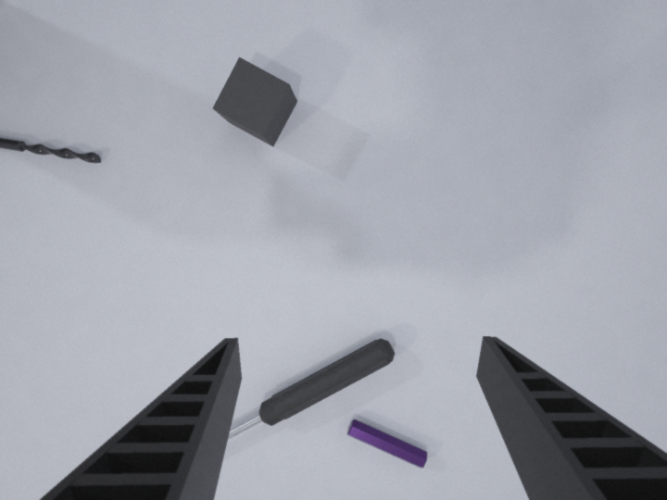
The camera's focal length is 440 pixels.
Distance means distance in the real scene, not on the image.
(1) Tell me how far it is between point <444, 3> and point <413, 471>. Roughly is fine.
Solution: about 0.24 m
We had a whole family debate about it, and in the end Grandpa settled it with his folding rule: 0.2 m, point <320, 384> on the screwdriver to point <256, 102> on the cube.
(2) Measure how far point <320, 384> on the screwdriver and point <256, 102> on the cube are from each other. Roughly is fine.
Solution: 0.2 m
